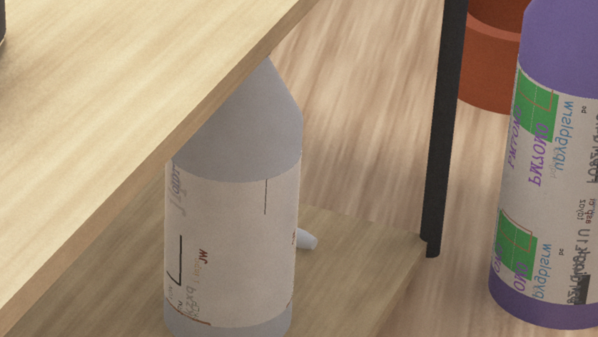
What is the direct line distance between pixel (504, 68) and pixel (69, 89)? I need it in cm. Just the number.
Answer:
50.2
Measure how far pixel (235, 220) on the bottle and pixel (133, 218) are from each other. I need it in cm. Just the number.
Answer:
14.2
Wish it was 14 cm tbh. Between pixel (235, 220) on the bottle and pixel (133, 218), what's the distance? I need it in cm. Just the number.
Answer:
14.2
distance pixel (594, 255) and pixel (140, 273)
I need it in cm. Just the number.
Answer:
21.7
